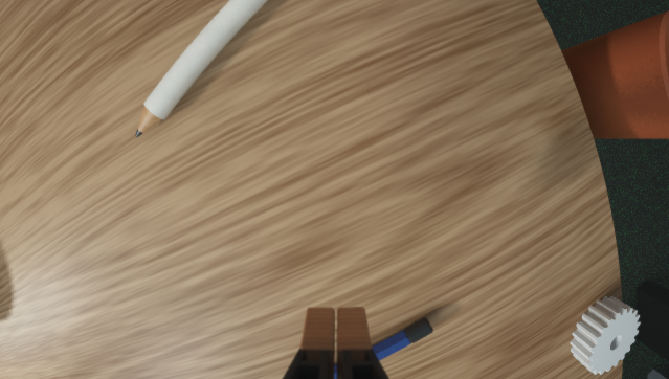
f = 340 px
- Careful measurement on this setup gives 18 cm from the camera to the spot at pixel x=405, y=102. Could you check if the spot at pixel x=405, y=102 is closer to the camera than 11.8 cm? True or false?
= false
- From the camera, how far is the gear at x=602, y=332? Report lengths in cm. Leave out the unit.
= 17.5
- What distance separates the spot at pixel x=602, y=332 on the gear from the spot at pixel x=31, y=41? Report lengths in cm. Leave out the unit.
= 47.5
